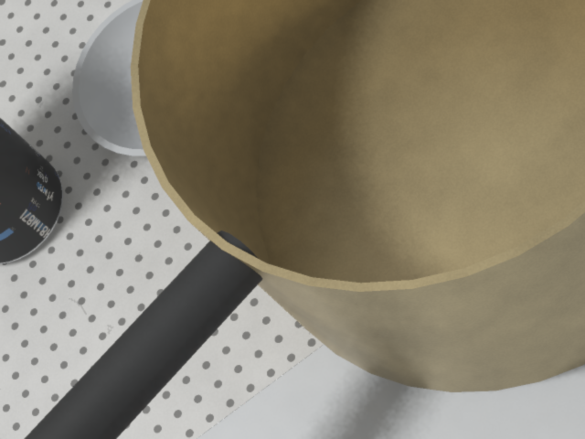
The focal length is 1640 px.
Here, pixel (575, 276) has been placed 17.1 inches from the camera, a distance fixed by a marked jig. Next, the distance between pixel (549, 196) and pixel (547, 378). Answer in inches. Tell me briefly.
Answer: Measured in 3D, the distance from pixel (549, 196) to pixel (547, 378) is 2.3 inches.
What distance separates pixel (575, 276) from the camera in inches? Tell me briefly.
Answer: The z-distance from the camera to pixel (575, 276) is 17.1 inches.
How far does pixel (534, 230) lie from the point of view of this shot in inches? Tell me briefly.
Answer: Pixel (534, 230) is at a depth of 20 inches.
